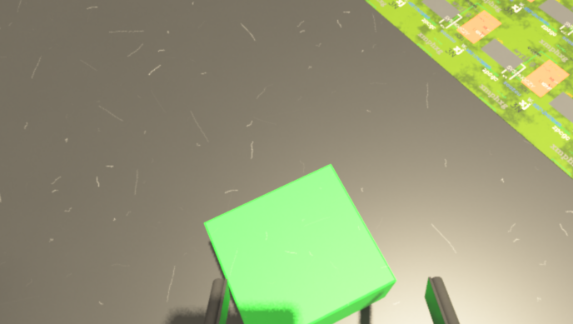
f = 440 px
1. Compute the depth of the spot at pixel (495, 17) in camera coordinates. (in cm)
126.3 centimeters
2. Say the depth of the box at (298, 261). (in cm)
20.3 centimeters
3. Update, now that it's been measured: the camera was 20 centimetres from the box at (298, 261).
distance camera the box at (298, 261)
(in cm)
20 centimeters
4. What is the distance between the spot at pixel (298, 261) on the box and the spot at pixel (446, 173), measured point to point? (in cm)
12.1 centimeters
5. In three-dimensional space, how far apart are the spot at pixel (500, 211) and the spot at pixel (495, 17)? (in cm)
118.6 centimeters
